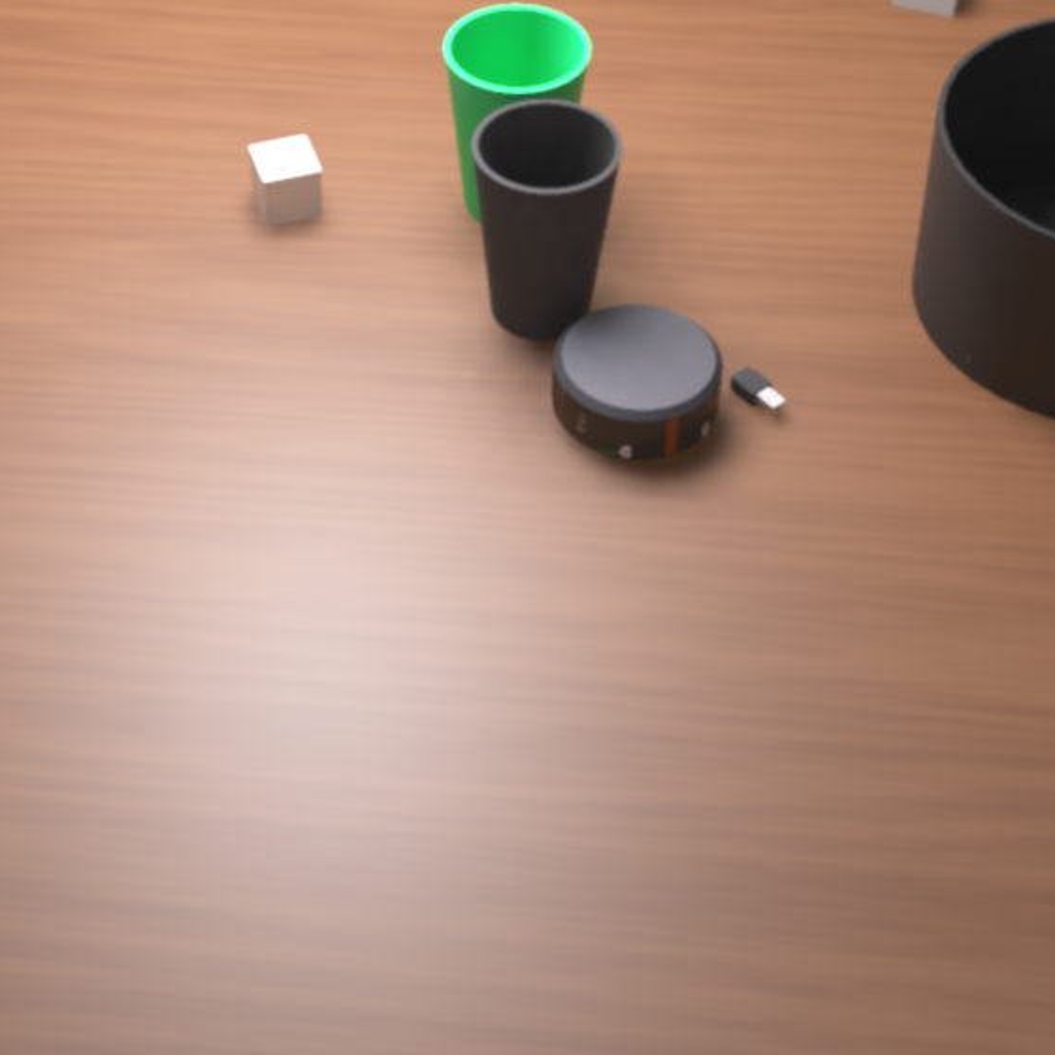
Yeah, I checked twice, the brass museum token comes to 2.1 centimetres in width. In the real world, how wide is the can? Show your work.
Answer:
Depth ≈ 118.0 cm
Opposite edges: (552, 381), (720, 381)
Span in pixels = 720 − 552 = 168 px
Focal length ≈ 2370 px
Physical span = depth × span in pixels ÷ focal length = 118.0 × 168 ÷ 2370 = 8.4 cm
